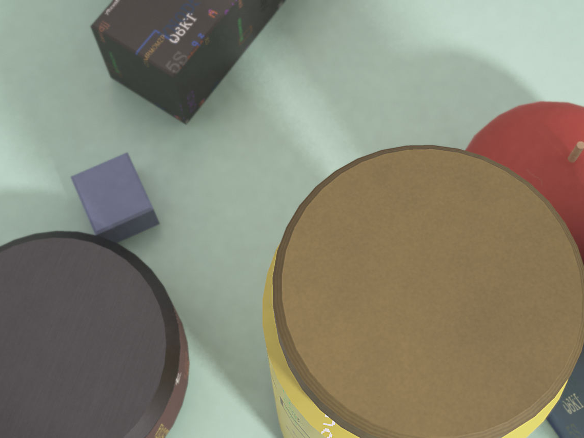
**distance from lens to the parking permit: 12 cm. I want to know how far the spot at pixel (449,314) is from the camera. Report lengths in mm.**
185 millimeters

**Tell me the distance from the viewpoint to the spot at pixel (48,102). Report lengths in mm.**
364 millimeters

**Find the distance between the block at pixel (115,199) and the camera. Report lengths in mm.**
330 millimeters

